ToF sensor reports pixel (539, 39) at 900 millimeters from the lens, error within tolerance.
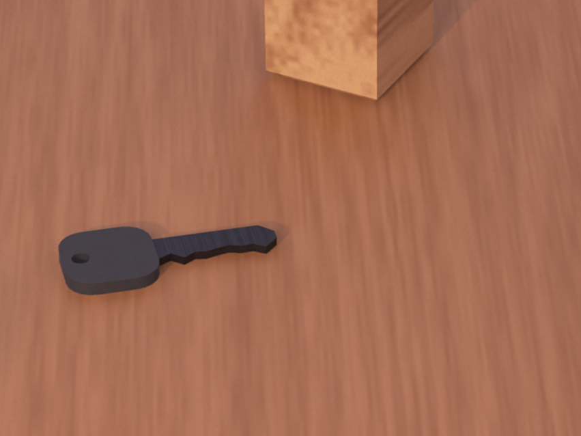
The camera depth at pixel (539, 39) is 900 millimeters.
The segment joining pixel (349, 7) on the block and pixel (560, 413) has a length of 153 millimeters.
